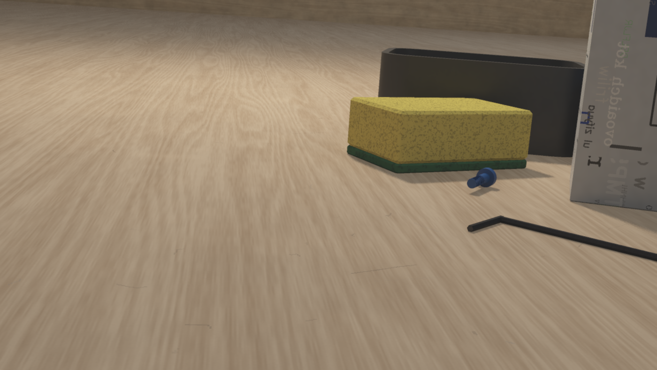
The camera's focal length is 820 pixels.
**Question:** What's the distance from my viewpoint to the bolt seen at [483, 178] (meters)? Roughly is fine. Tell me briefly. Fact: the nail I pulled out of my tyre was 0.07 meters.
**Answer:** Around 0.48 meters.

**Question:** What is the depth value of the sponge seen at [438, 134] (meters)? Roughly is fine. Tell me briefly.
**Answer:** Roughly 0.52 meters.

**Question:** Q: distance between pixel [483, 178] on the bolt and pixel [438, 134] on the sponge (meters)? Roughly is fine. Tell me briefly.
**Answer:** ~0.05 meters

